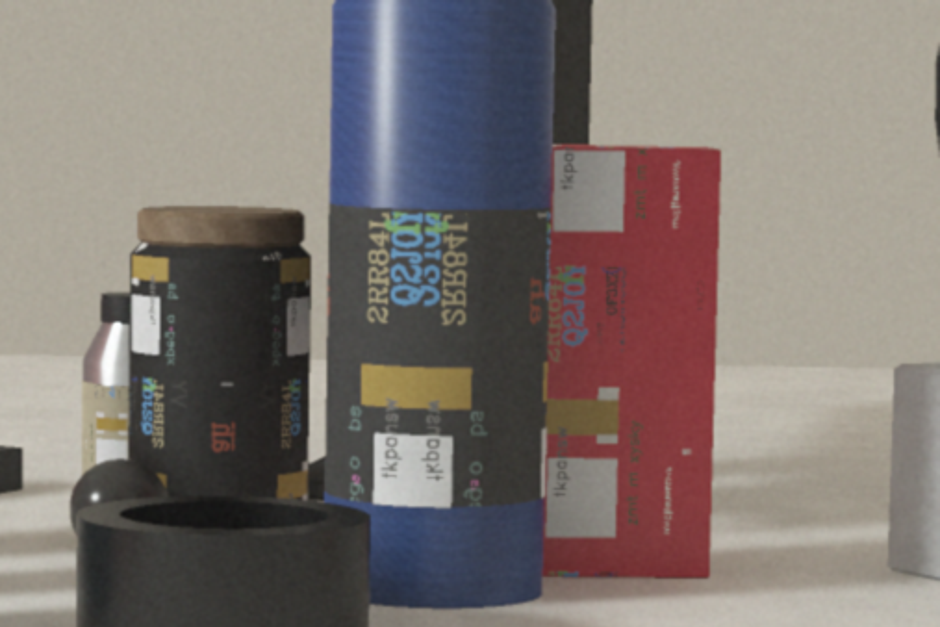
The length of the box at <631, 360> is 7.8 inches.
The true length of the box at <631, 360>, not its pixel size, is 7.8 inches.
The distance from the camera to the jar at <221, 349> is 66.1 inches.
